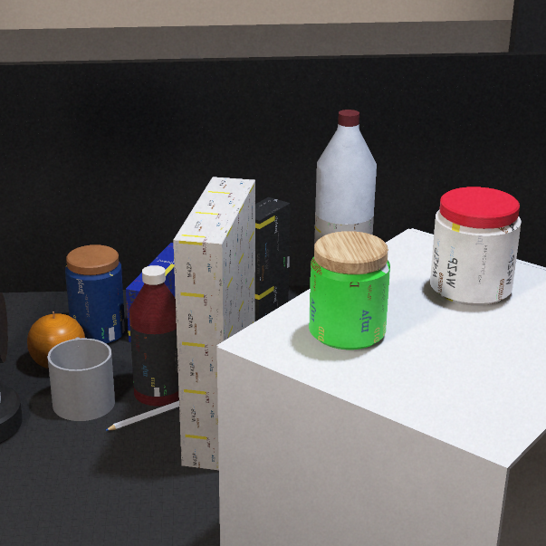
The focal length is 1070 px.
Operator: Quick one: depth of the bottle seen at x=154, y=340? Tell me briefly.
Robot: Roughly 138.2 cm.
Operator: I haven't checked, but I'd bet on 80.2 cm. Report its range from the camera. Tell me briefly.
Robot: Around 138.2 cm.
